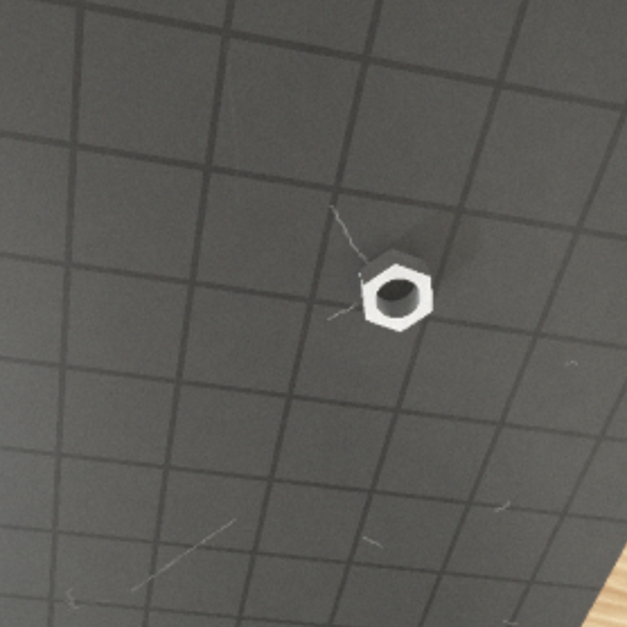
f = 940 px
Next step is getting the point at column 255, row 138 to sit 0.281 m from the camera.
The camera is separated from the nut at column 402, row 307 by 0.231 m.
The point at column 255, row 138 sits 0.212 m from the camera.
